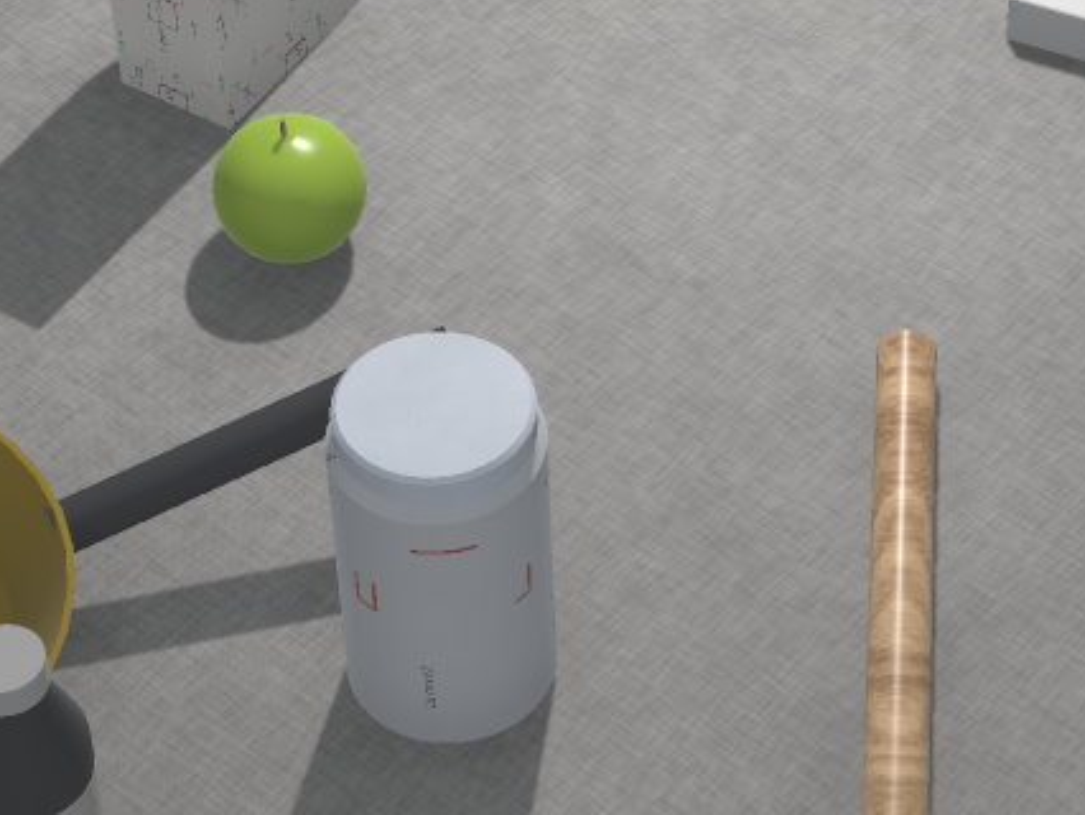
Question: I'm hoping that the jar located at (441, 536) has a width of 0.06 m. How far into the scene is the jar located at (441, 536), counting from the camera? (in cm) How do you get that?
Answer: Actual size ≈ 8.1 cm
Opposite edges: (334, 548), (552, 526)
Size in pixels = √((552 − 334)² + (548 − 526)²) = 219 px
Focal length ≈ 3980 px
Depth = focal length × actual size / size in pixels = 3980 × 8.1 / 219 = 147.2 cm
